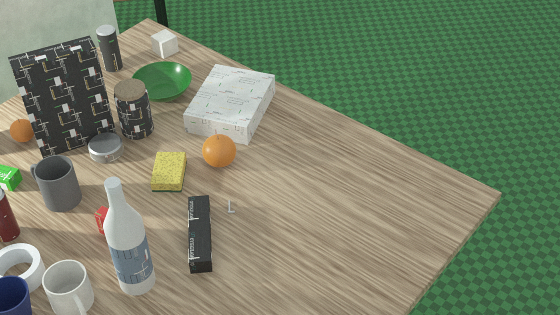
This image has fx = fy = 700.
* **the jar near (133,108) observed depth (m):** 1.74
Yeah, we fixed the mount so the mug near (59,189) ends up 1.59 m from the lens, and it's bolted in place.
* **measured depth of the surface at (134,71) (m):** 2.03
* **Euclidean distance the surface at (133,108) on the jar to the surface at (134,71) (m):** 0.32
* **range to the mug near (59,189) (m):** 1.59
